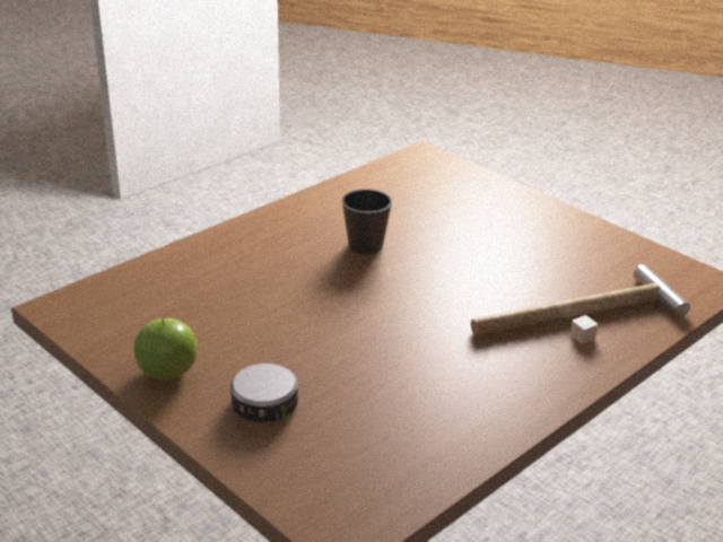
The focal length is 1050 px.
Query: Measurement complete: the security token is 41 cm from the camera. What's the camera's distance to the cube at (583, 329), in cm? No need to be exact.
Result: 146 cm
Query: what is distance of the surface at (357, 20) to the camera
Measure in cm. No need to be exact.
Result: 454 cm
